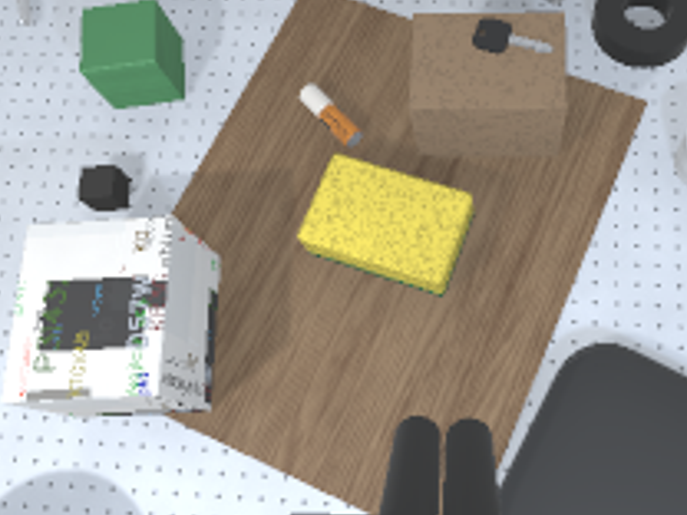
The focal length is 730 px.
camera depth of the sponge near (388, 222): 436 mm
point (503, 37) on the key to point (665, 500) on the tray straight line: 280 mm
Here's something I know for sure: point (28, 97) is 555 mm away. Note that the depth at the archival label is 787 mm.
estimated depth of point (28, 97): 555 mm
